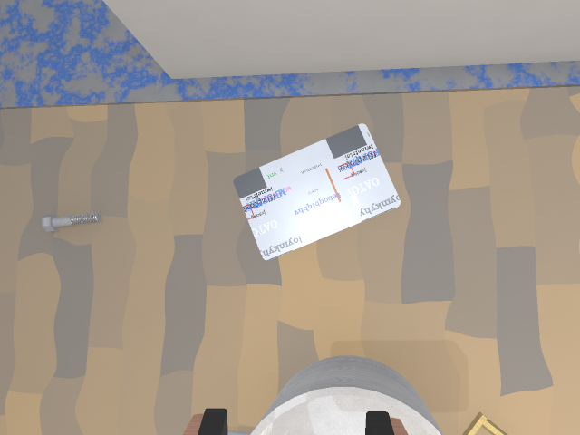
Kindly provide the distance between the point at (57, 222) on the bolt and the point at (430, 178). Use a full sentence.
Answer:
The direct distance between the point at (57, 222) on the bolt and the point at (430, 178) works out to 8.8 inches.
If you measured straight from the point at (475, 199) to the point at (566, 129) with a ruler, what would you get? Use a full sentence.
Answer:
The point at (475, 199) and the point at (566, 129) are 2.5 inches apart.
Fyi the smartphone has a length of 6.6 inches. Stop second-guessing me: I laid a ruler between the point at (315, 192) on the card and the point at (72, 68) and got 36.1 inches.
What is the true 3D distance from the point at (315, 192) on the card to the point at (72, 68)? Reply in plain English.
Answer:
Straight-line distance, the point at (315, 192) on the card to the point at (72, 68): 36.1 inches.
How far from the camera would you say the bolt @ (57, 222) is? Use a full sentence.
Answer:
The z-distance from the camera to the bolt @ (57, 222) is 11.2 inches.
